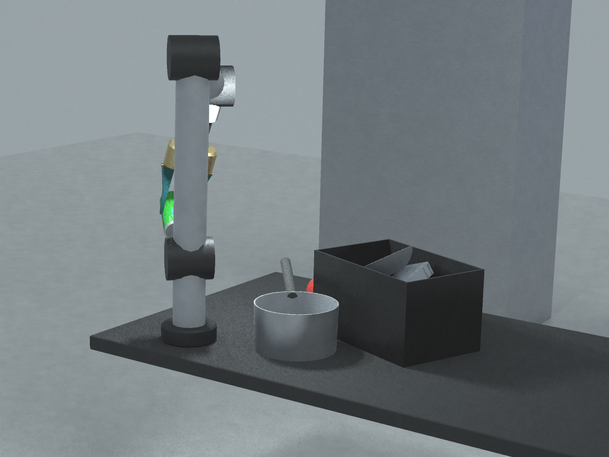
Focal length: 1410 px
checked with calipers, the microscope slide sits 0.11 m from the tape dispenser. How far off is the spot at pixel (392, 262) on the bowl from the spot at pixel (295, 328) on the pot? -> Estimated: 0.25 m.
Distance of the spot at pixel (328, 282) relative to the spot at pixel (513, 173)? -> Approximately 2.04 m.
